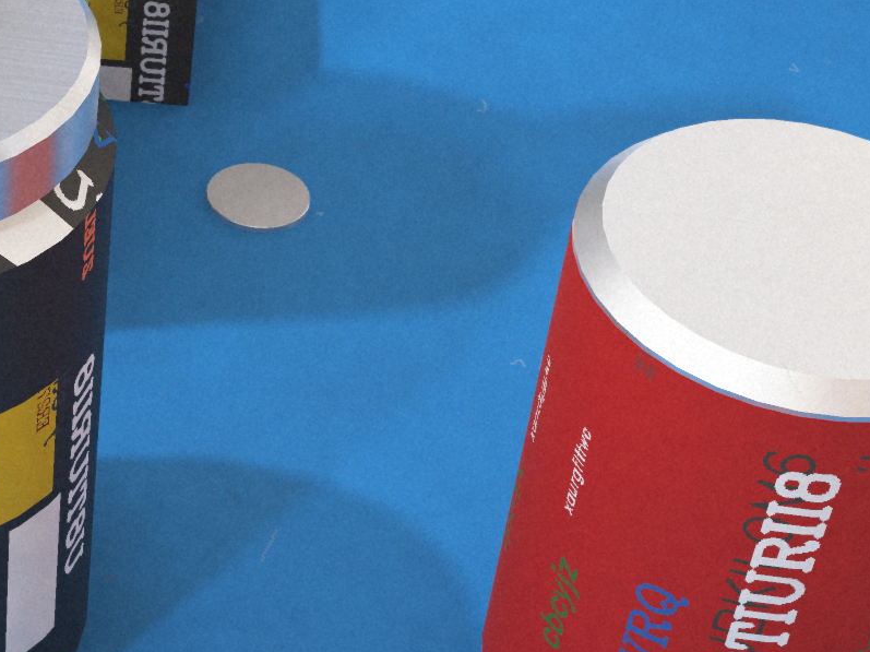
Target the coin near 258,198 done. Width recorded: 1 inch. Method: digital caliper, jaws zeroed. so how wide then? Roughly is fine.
1 inch

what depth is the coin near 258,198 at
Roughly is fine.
about 23 inches

